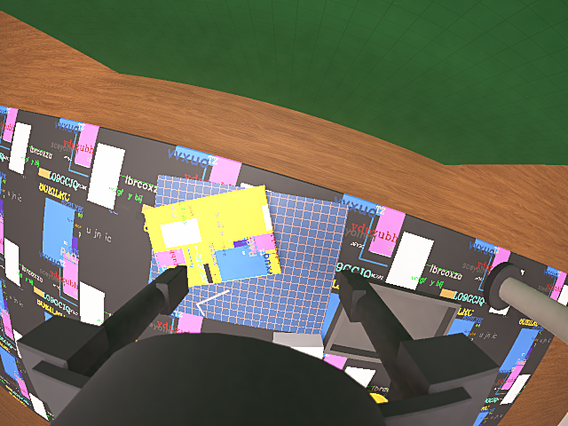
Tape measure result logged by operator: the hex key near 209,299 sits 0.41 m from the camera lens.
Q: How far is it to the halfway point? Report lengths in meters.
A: 0.205
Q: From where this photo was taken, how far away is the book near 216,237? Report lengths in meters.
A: 0.383
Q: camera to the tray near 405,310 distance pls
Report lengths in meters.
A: 0.417
